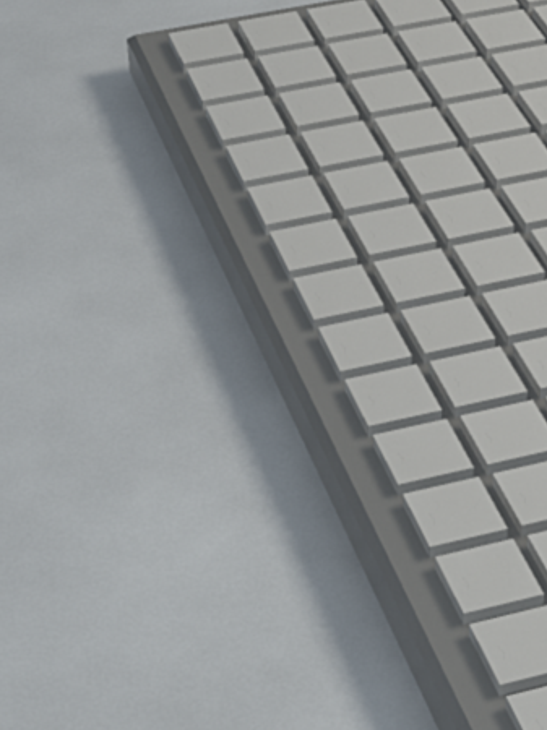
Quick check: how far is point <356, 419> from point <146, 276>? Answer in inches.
3.4

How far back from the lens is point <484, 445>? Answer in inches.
16.7

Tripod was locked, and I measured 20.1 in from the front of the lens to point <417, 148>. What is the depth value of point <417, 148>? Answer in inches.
20.1

